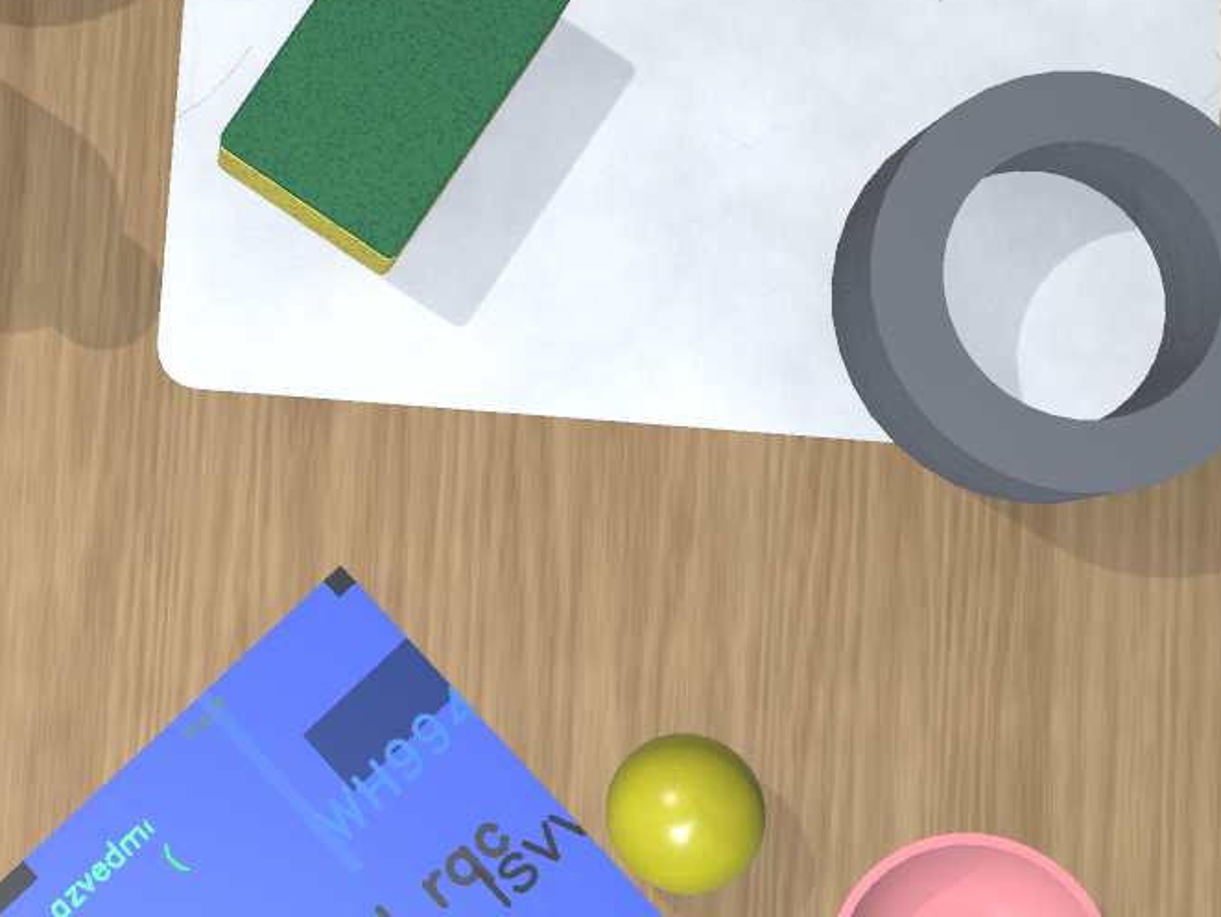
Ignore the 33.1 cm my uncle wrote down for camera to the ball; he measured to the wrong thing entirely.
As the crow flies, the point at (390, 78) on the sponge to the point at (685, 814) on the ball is 21.2 cm.
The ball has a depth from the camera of 78 cm.
